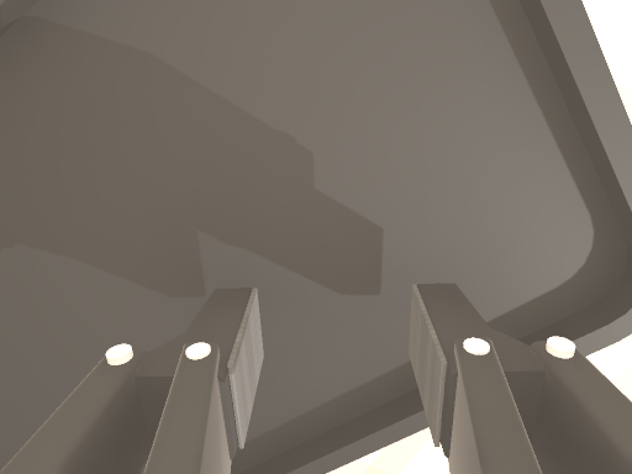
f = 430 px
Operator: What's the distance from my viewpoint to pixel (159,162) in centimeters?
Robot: 11.3 centimetres.
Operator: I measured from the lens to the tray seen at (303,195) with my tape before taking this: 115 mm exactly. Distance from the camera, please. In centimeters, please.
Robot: 11.5 centimetres.
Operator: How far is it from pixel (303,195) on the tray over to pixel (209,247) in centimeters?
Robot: 3.1 centimetres.
